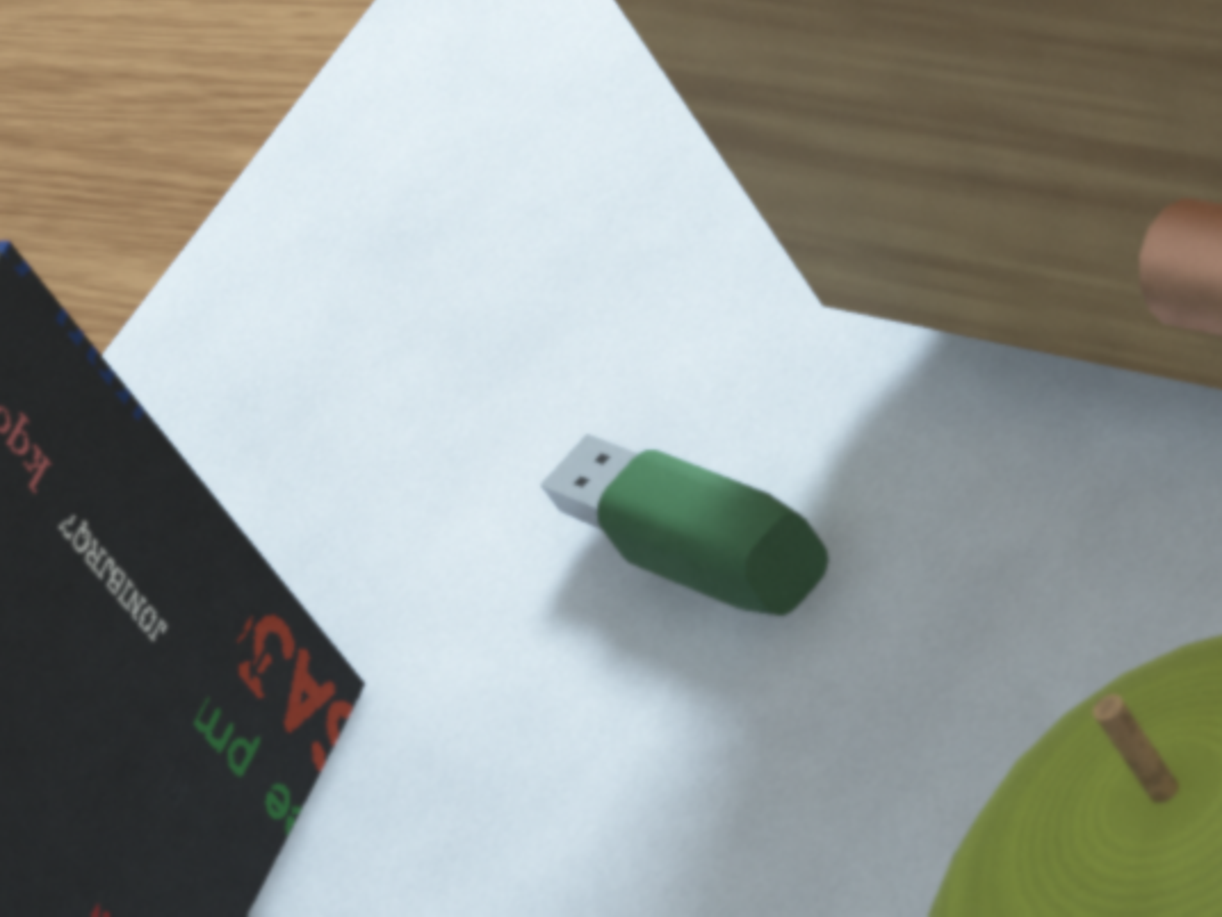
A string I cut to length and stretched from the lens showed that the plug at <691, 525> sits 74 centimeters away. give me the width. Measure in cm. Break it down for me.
Distance from the camera ≈ 74.0 cm (from the question)
Endpoints: (663, 575), (707, 470)
Apparent size = √((707 − 663)² + (575 − 470)²) = 114 px
Focal length ≈ 5180 px
Real size = distance from the camera × apparent size / focal length = 74.0 × 114 / 5180 = 1.6 cm
